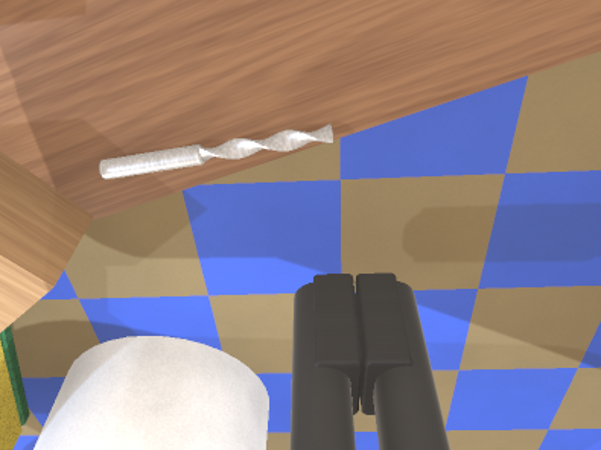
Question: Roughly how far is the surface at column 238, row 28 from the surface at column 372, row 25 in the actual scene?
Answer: 1.2 in.

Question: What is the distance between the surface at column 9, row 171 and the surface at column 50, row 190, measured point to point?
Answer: 0.4 in.

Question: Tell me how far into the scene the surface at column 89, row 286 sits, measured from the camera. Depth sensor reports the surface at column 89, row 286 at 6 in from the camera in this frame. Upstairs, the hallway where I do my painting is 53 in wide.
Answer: 6 in.

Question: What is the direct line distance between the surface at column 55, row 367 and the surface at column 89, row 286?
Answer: 1.9 in.

